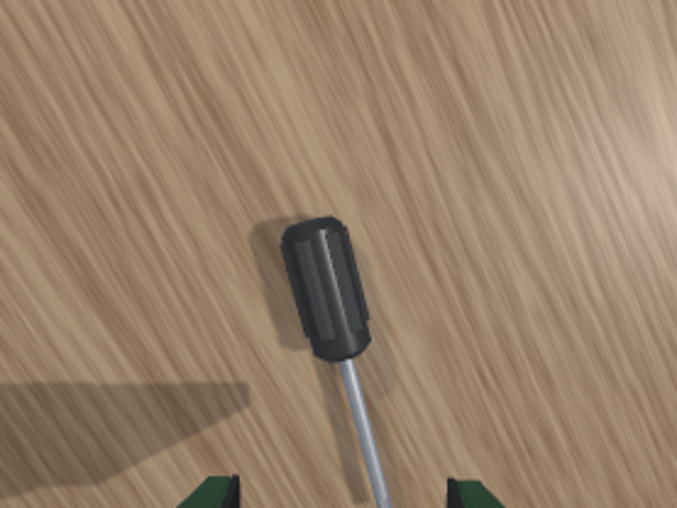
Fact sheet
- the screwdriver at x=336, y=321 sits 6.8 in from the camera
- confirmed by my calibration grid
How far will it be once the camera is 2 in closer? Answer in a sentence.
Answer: That comes to 4.8 in.
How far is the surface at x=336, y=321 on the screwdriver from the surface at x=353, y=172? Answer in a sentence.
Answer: I get 2.2 in.
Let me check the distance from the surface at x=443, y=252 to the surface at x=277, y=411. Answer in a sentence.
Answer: It comes to 3.5 in.
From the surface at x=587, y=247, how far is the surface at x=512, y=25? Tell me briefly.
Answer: 3.4 in
